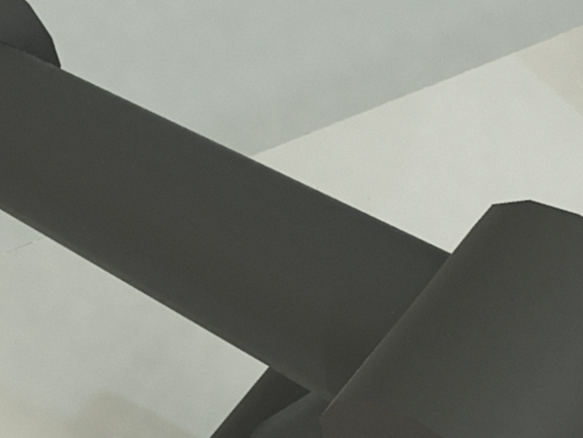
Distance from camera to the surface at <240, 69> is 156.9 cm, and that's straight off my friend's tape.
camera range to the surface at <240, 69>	156.9 cm
